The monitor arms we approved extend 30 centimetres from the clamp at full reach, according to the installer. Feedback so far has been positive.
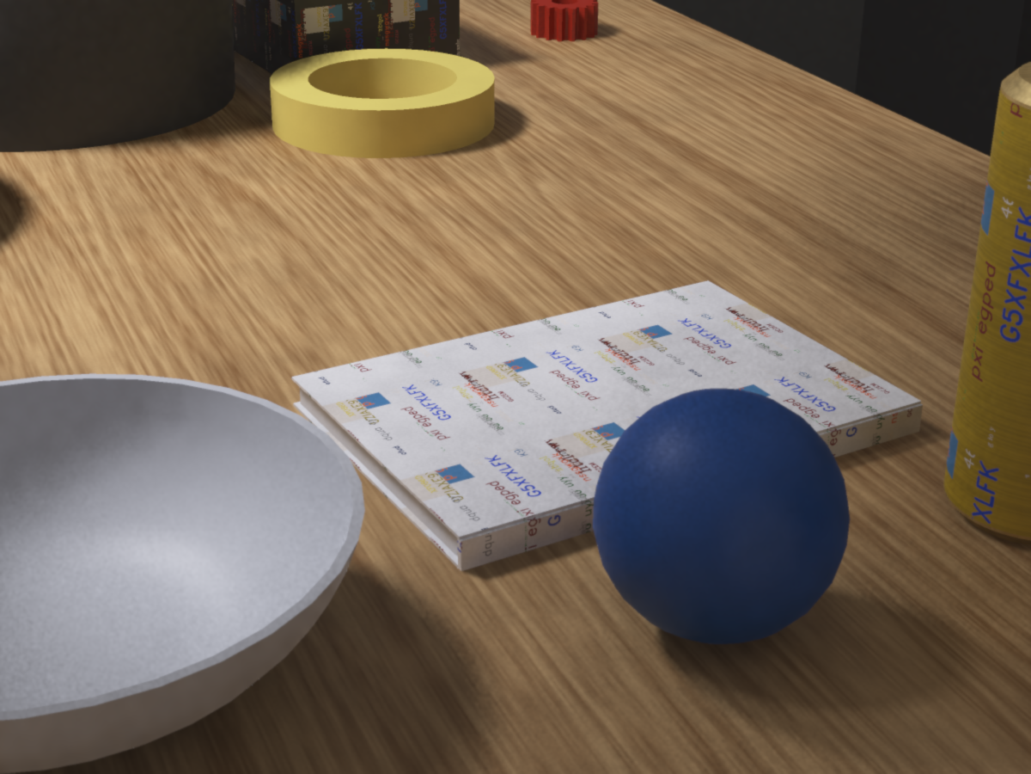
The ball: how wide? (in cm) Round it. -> Around 6 centimetres across.
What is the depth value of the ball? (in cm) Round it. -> I'd estimate 40 centimetres.
